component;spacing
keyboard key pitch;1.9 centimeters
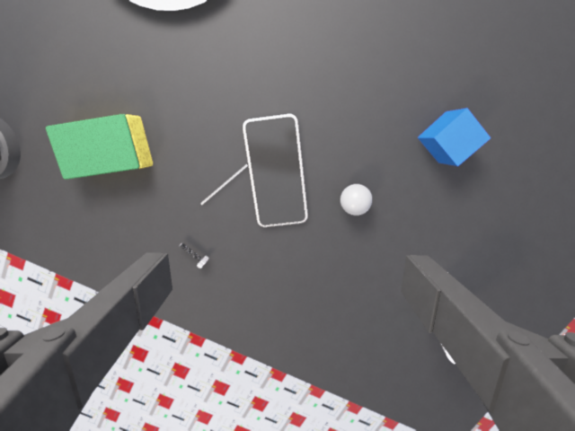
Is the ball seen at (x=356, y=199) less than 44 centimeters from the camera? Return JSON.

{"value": true}

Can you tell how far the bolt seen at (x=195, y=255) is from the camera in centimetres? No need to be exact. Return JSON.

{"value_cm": 40}

